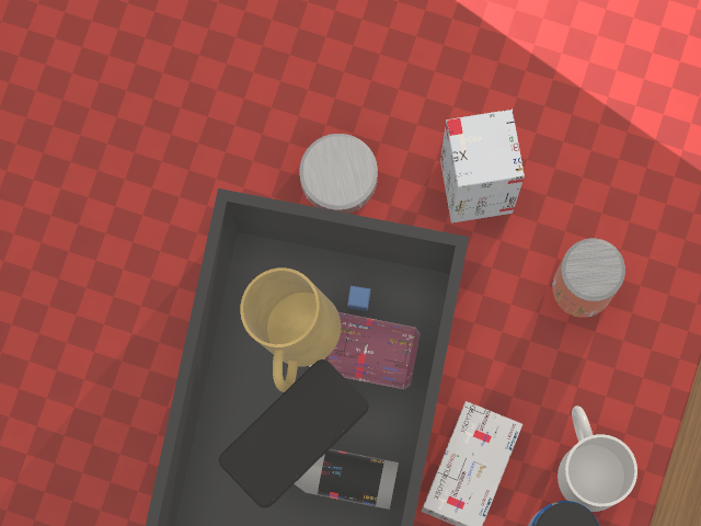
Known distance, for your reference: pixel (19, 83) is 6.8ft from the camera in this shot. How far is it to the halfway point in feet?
3.4ft.
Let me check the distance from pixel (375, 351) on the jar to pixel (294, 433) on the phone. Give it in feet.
Approximately 0.4ft.
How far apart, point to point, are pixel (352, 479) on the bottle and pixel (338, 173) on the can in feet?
Approximately 1ft.
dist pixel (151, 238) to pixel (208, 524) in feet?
Approximately 0.9ft.
